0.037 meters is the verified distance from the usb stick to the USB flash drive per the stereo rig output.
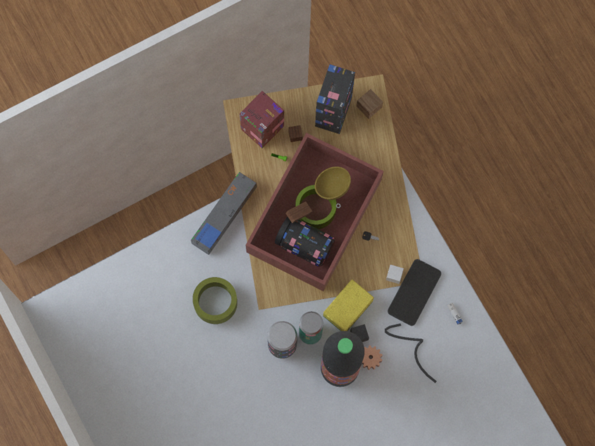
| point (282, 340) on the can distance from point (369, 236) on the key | 0.35 meters |
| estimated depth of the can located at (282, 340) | 3.23 meters |
